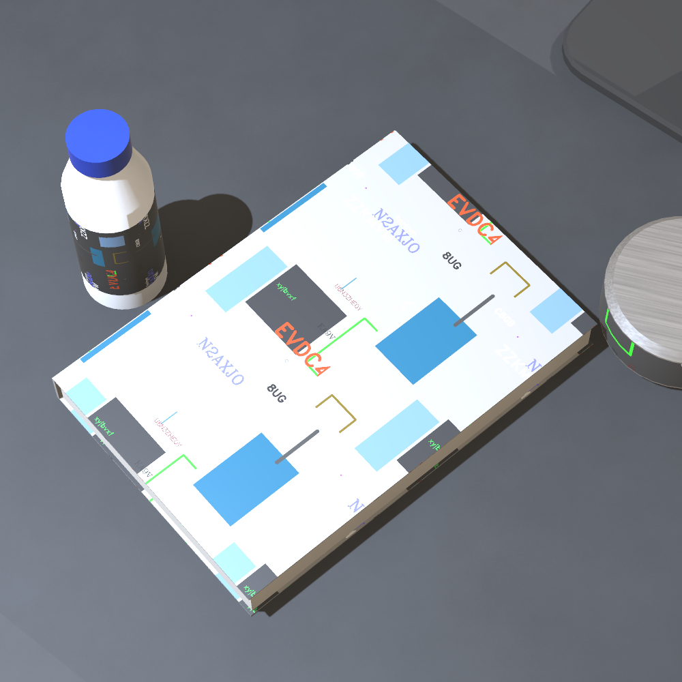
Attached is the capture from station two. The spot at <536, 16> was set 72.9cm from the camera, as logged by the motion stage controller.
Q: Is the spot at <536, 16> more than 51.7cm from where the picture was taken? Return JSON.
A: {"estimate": true}
